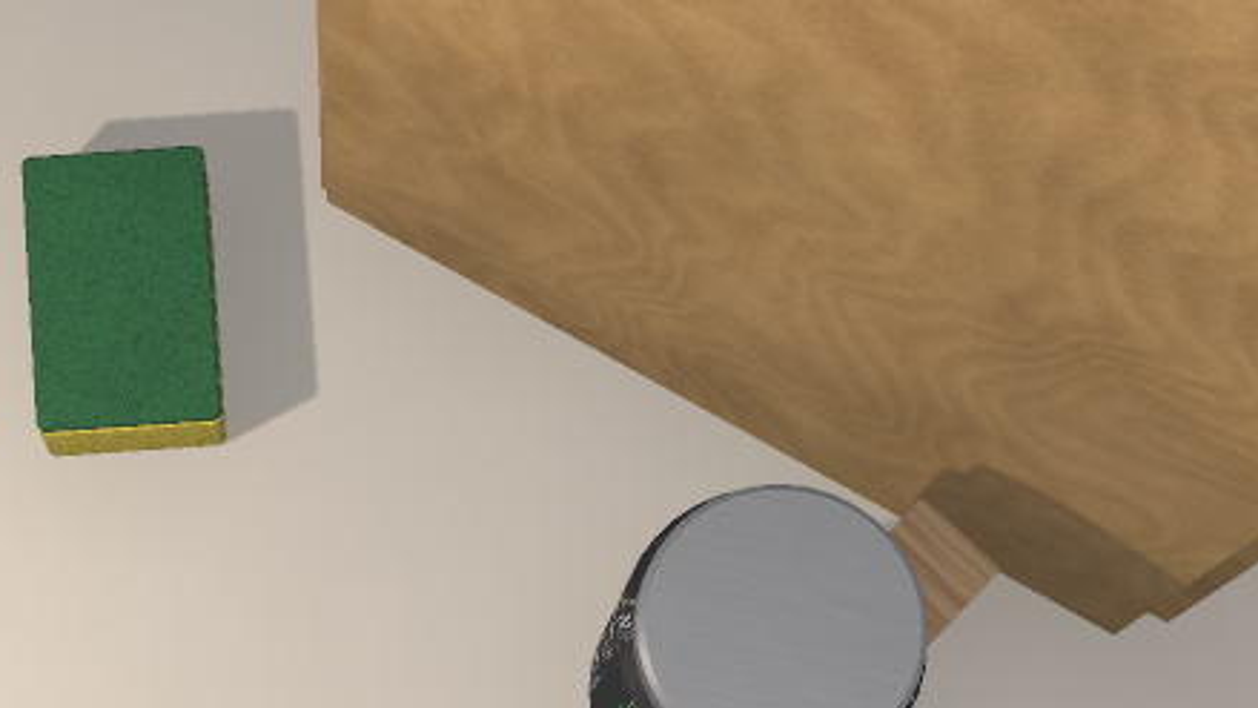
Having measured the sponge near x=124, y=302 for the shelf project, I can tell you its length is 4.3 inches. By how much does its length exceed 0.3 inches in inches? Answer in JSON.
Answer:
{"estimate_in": 4}
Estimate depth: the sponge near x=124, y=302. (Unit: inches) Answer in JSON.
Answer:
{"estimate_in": 41.5}
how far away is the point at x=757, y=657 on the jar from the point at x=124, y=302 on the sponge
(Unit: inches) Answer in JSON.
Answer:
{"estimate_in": 11.1}
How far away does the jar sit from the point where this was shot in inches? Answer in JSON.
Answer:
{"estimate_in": 36.6}
